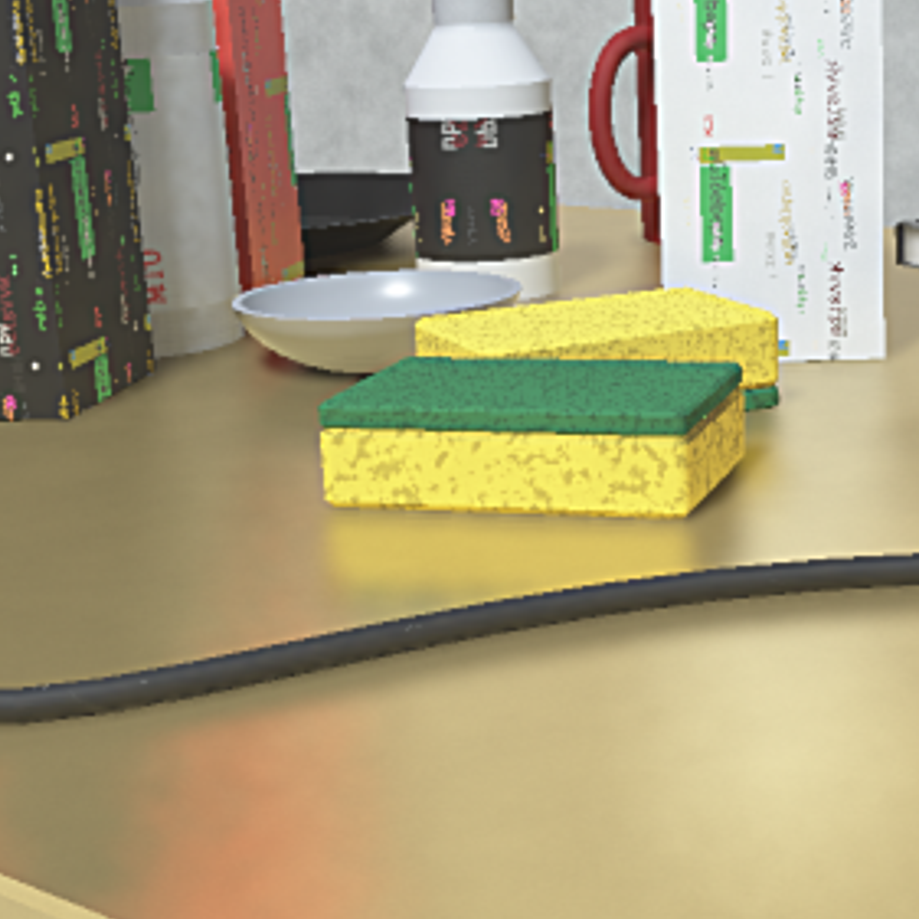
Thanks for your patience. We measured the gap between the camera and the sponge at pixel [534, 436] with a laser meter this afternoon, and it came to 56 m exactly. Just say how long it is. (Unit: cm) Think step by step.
56 m can't be right, so I'll go by the picture.
Depth ≈ 55.5 cm
Endpoints: (321, 434), (743, 440)
Span in pixels = √((743 − 321)² + (440 − 434)²) = 422 px
Focal length ≈ 2240 px
True span = depth × span in pixels / focal length = 55.5 × 422 / 2240 = 10.5 cm
